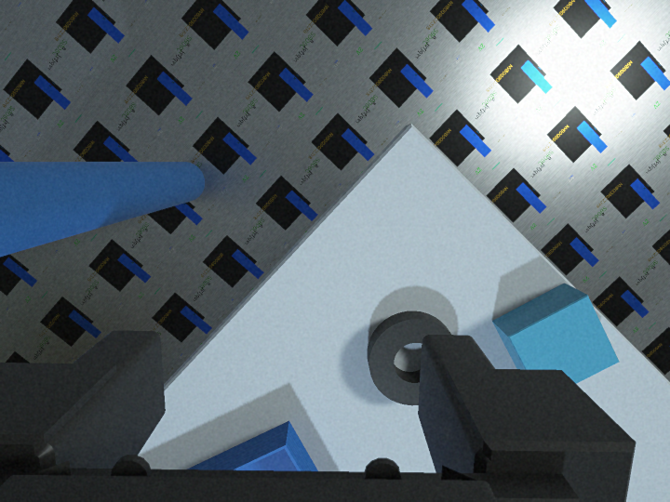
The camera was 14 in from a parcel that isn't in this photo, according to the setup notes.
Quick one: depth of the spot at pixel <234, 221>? ~42.4 in.
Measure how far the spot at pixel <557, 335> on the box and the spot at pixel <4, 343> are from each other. ~49.2 in.
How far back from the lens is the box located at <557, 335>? ~13 in.
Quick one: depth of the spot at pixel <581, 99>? ~41 in.
